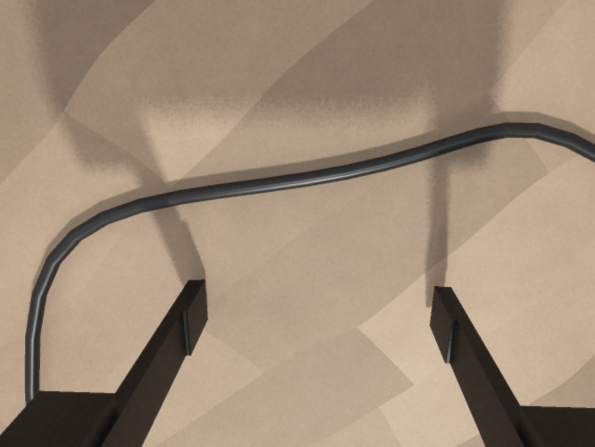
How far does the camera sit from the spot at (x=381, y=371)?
14.2 cm
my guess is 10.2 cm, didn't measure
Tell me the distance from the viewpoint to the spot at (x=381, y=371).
14.2 cm
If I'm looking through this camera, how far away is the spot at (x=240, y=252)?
12.8 cm
